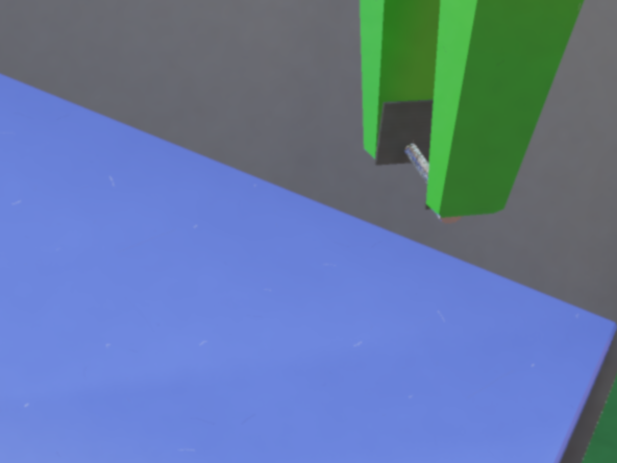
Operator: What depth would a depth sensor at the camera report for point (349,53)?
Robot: It's roughly 43.8 inches from the lens.
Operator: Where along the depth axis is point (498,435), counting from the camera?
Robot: It's 39.4 inches away.
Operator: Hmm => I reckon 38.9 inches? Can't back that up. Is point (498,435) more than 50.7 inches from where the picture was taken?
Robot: No.
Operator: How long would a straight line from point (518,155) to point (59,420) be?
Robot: Roughly 21.4 inches.
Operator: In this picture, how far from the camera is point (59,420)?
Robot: Maybe 36.3 inches.
